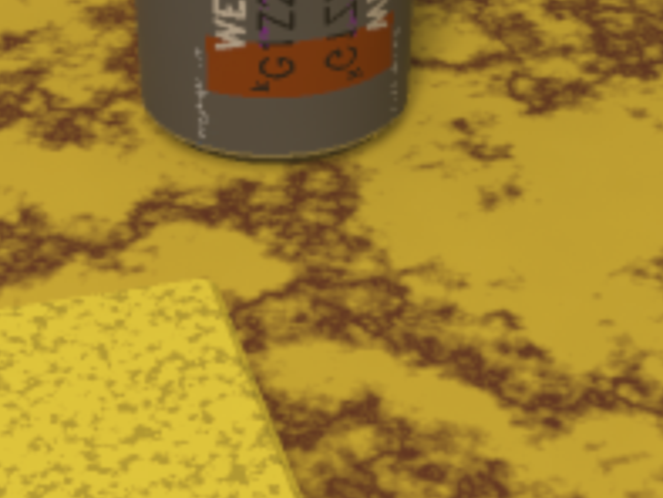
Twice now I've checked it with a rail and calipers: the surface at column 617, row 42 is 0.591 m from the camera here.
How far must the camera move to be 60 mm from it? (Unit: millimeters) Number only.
531
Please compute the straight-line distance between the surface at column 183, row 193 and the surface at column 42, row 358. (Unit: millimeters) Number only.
122
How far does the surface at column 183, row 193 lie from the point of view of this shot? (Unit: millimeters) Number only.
521
